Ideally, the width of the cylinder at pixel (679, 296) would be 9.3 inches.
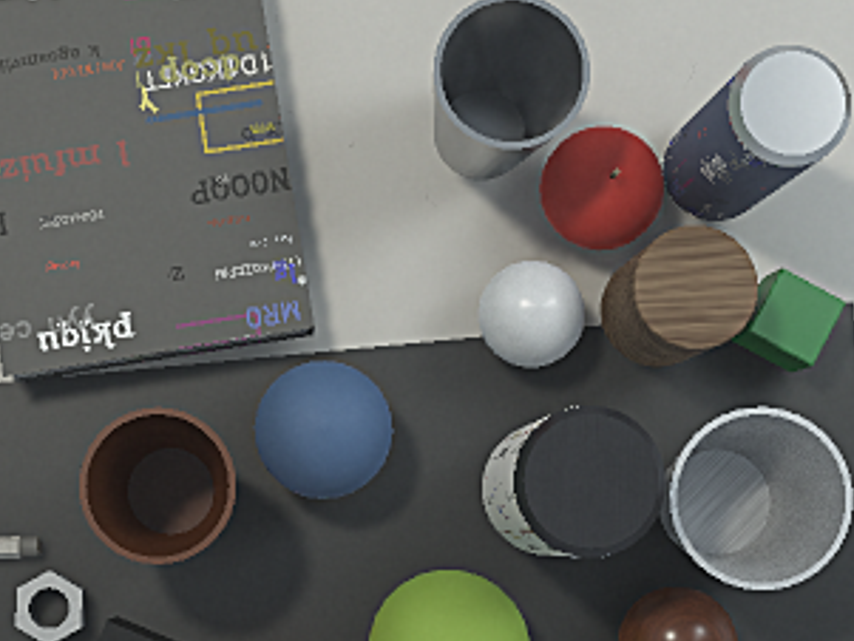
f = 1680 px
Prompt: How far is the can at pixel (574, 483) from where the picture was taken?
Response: 28.5 inches.

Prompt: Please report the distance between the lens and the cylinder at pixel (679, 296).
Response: 30.3 inches.

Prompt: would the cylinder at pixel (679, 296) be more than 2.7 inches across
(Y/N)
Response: N.

